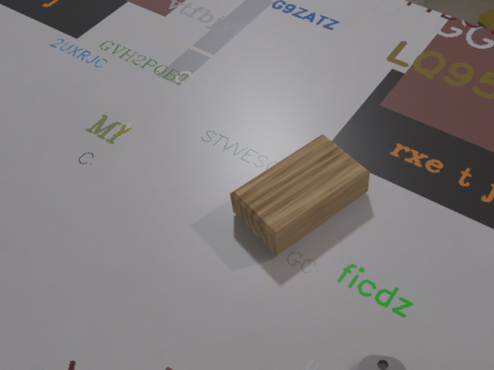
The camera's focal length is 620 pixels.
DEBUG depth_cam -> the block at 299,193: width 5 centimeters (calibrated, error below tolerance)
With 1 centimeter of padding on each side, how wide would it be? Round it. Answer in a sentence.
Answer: That would be 7 centimeters.
